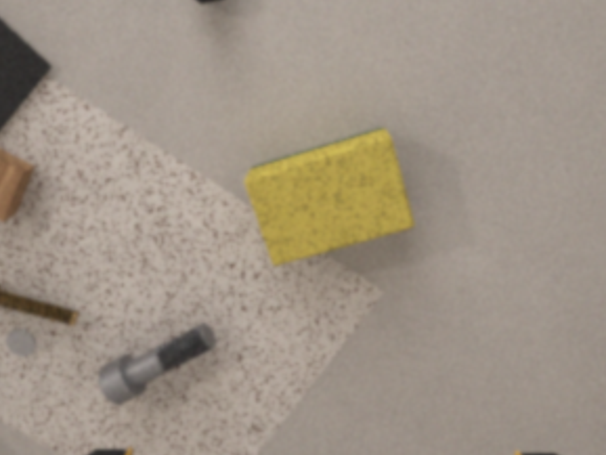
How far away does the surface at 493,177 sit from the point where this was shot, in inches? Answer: The surface at 493,177 sits about 16.2 inches away.
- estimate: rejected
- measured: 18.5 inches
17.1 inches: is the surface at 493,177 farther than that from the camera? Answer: Yes
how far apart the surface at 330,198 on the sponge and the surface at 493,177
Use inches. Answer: It comes to 5 inches.
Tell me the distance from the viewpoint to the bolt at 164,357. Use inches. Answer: That's 19.3 inches.
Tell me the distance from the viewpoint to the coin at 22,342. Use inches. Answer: The camera is 20.4 inches from the coin at 22,342.
